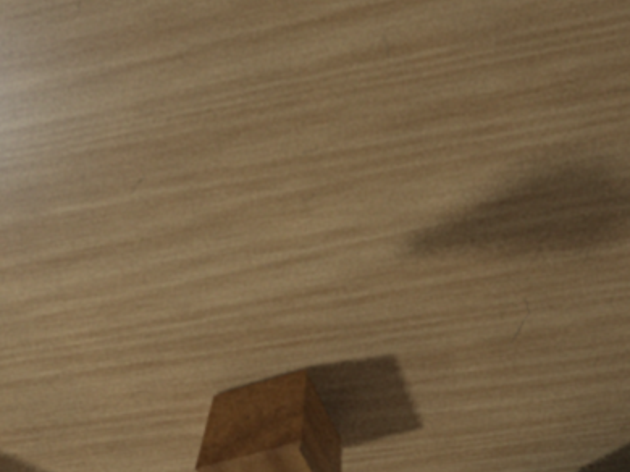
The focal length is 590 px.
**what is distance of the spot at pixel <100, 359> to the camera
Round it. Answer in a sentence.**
It's about 16 cm away.

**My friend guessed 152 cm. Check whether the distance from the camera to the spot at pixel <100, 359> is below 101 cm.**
Yes.

